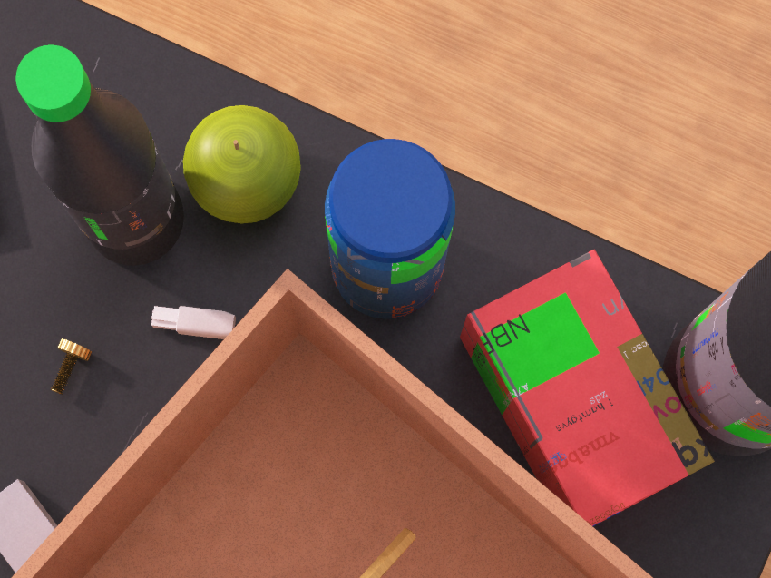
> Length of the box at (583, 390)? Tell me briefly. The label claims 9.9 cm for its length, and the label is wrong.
My estimate is 13.2 cm.
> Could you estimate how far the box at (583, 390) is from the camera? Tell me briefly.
77.2 cm or so.
